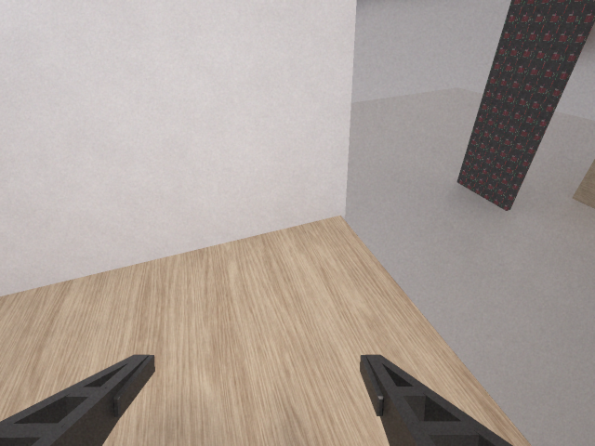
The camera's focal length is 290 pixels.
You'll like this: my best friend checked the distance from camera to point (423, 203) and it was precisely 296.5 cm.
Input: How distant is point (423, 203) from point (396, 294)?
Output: About 258.5 cm
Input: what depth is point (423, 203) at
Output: 296.5 cm
